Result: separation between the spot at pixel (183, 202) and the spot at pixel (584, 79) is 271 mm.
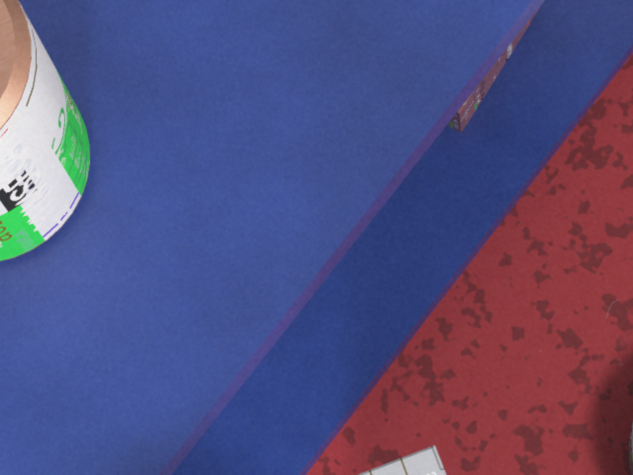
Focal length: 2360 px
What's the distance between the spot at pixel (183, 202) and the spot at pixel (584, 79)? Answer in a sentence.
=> The Euclidean distance from the spot at pixel (183, 202) to the spot at pixel (584, 79) measures 271 mm.
